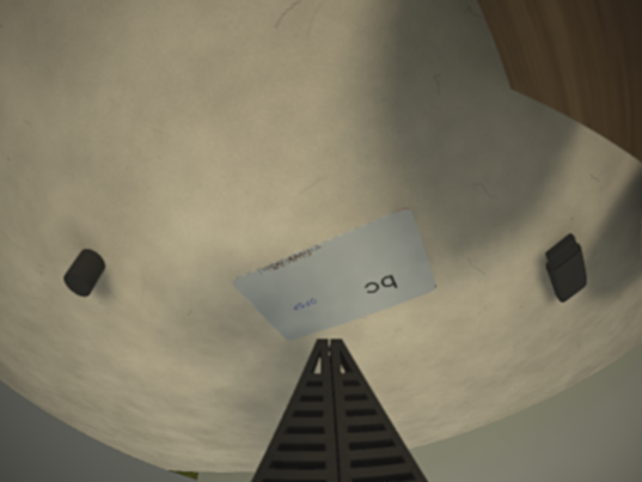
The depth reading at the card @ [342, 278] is 143 mm.
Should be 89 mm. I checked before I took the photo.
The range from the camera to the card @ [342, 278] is 89 mm.
